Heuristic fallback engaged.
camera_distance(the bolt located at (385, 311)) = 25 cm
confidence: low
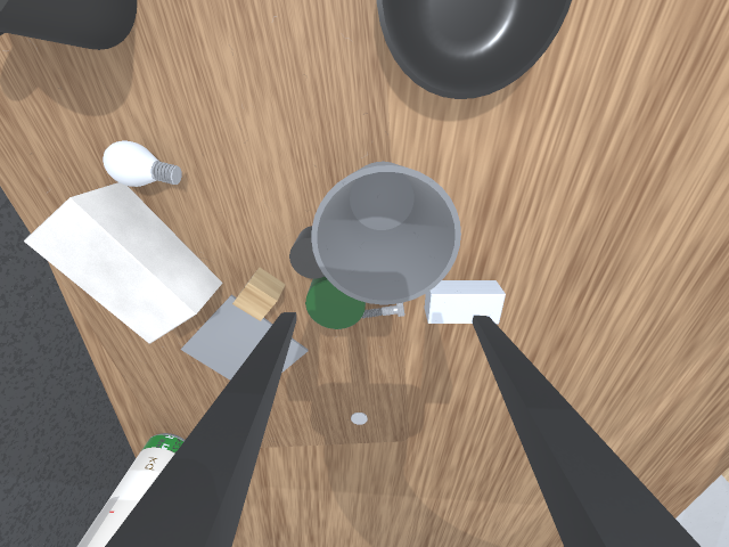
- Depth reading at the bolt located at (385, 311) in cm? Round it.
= 29
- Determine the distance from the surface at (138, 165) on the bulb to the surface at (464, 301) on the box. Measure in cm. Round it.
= 26
